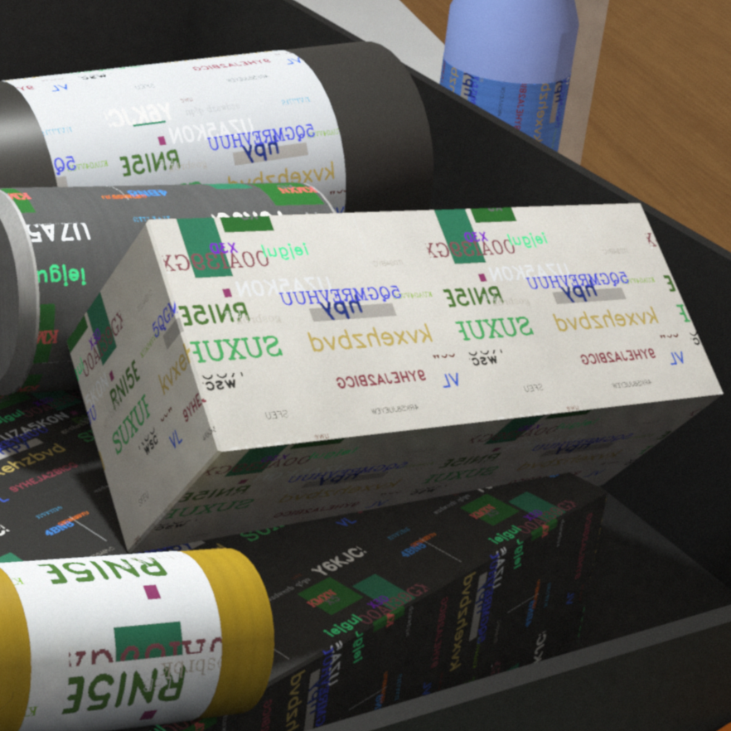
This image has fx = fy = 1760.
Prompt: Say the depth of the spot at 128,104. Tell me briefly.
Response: That's 63.6 centimeters.

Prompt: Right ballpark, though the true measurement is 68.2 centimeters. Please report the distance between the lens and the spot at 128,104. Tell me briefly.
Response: It's 68.2 centimeters.

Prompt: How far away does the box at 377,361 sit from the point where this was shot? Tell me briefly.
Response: That's 53.8 centimeters.

